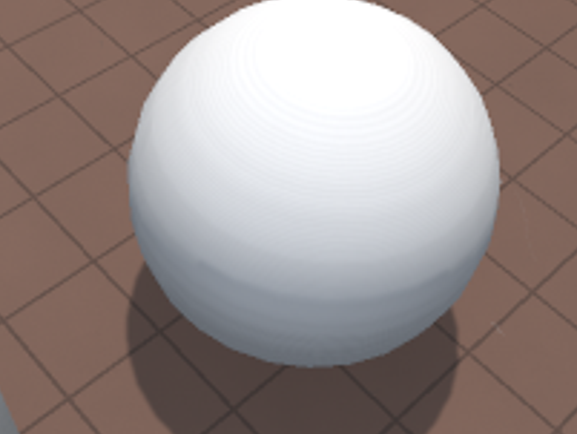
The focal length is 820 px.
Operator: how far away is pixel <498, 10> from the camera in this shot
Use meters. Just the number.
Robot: 0.241
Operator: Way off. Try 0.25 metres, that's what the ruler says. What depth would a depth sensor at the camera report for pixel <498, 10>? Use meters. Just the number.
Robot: 0.25
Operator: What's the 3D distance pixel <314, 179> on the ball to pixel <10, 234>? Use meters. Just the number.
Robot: 0.092
